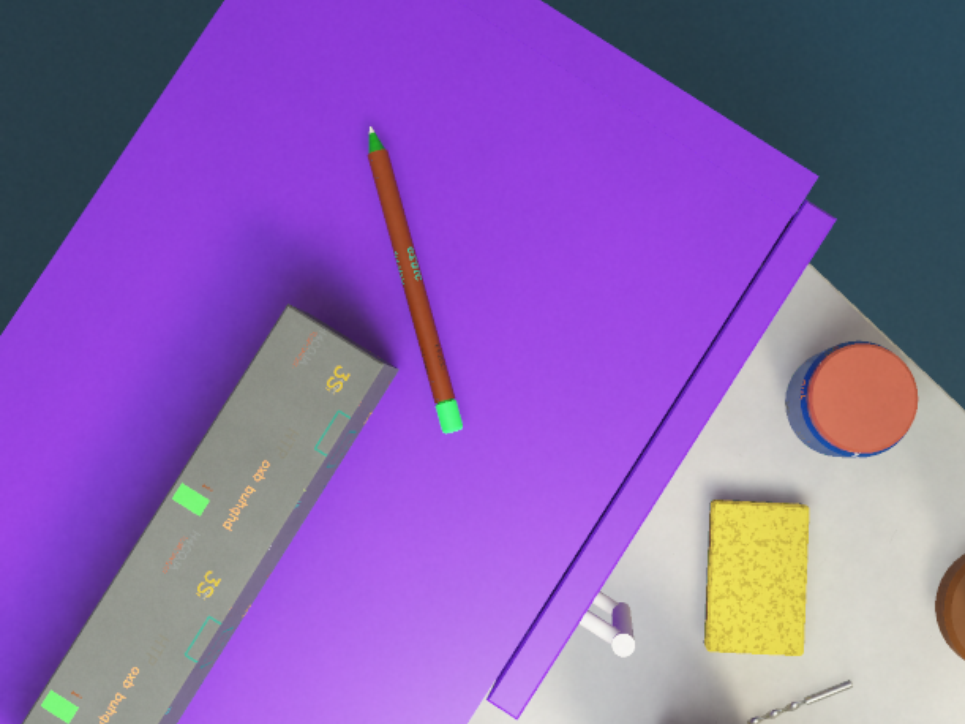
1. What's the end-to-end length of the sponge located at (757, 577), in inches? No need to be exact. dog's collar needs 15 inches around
4 inches.
